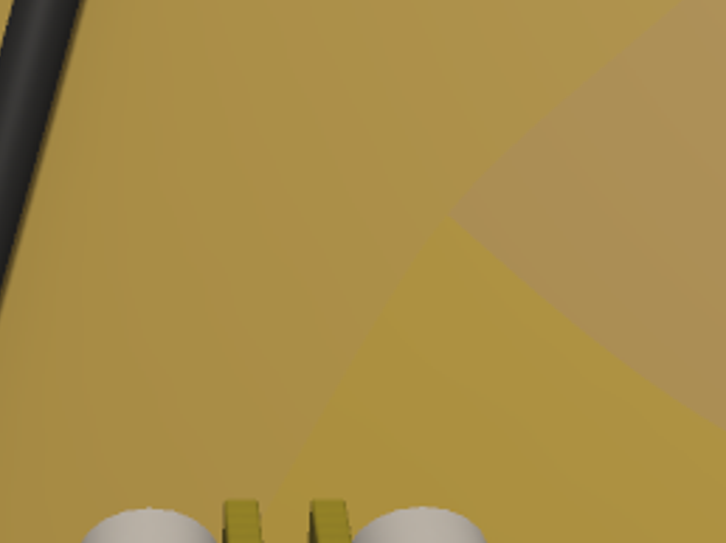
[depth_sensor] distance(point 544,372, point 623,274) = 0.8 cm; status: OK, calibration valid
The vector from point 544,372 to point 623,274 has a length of 0.8 cm.
